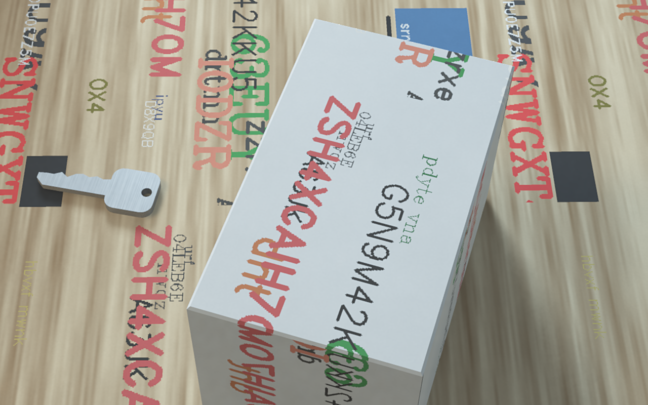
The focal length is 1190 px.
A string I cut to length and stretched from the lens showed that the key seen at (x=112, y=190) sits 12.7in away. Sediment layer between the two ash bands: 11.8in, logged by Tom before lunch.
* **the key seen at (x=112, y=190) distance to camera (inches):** 12.7
